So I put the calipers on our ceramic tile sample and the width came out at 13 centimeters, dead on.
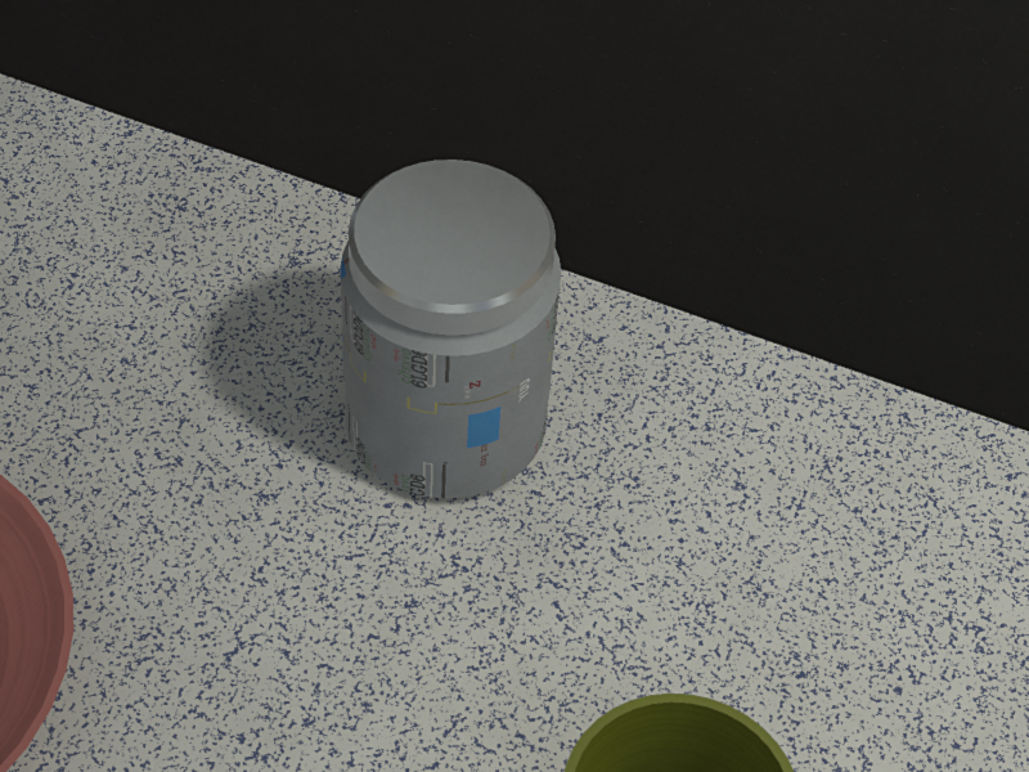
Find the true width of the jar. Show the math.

Distance ≈ 69.2 cm
Endpoints: (342, 328), (555, 328)
Apparent size = 555 − 342 = 213 px
Focal length ≈ 2040 px
Real size = distance × apparent size / focal length = 69.2 × 213 / 2040 = 7.2 cm
